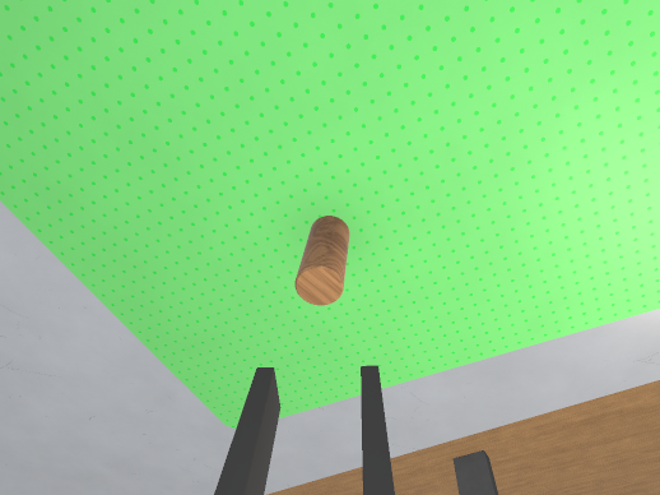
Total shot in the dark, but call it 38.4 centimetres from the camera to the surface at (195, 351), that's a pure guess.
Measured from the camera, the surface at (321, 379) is 36.7 centimetres away.
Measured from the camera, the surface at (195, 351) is 36.3 centimetres away.
